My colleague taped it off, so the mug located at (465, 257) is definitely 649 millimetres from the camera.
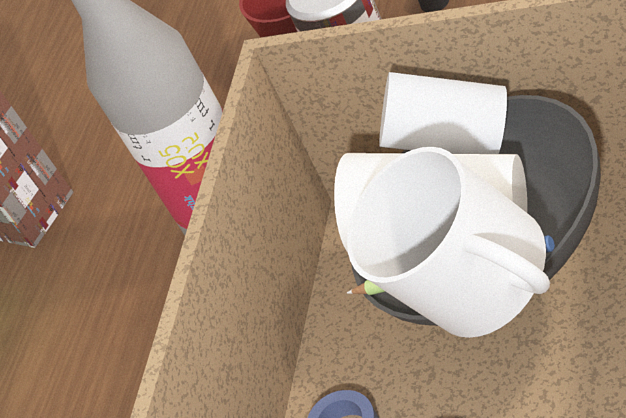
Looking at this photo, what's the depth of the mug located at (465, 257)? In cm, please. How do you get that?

Distance from the camera = 64.9 cm (as stated)
There's nothing to calculate: the depth is 64.9 cm.
